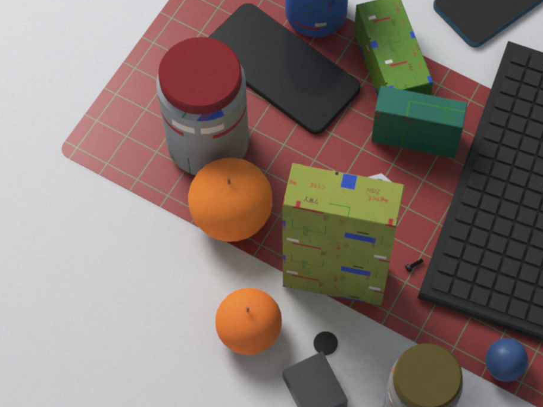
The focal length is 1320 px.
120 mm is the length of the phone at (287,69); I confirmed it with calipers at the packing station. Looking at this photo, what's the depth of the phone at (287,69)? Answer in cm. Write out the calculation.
Actual span = 12.0 cm (your figure)
Endpoints: (223, 23), (341, 112)
Apparent span = √((341 - 223)² + (112 - 23)²) = 148 px
Distance = focal length × actual span / apparent span = 1320 × 12.0 / 148 = 107.0 cm
